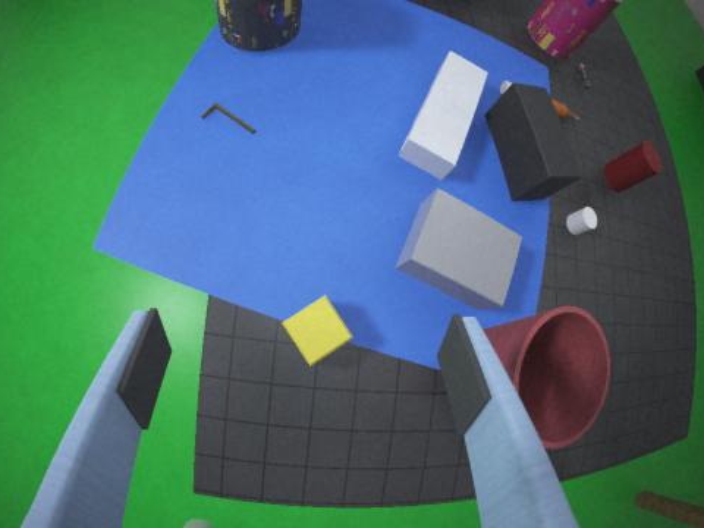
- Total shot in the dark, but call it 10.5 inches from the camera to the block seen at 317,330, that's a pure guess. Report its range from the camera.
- I'd estimate 8.1 inches.
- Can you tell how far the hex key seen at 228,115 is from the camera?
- The depth is 9.9 inches.
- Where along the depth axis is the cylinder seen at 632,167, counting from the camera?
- It's 11.1 inches away.
